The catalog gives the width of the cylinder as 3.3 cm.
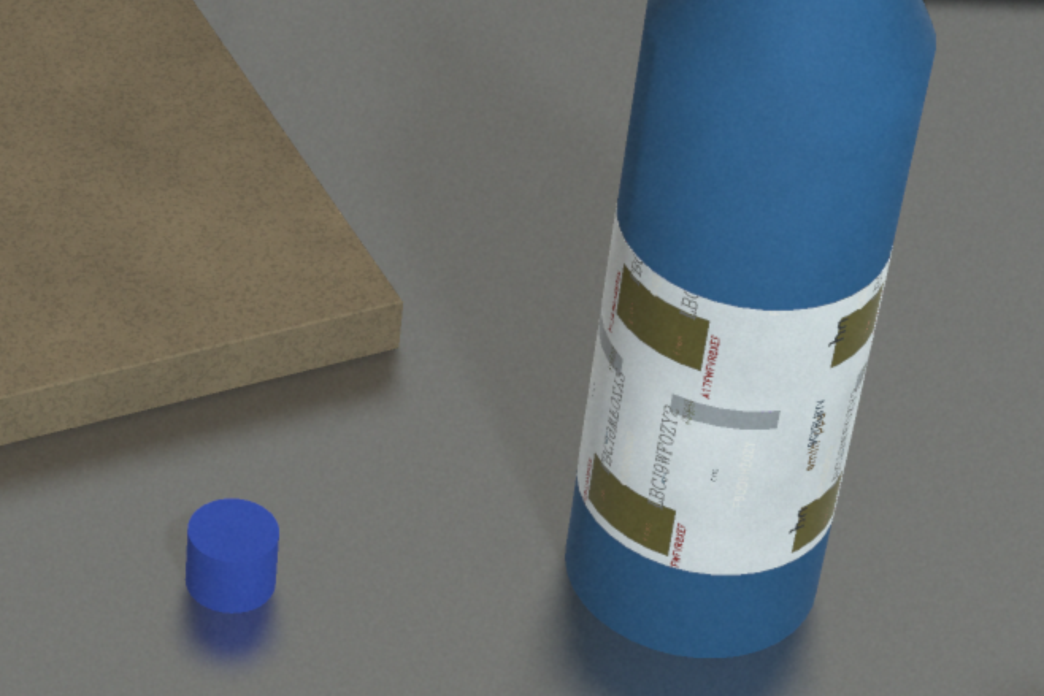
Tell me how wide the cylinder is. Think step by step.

True size ~ 3.3 cm (your figure)
Answer: 3.3 cm
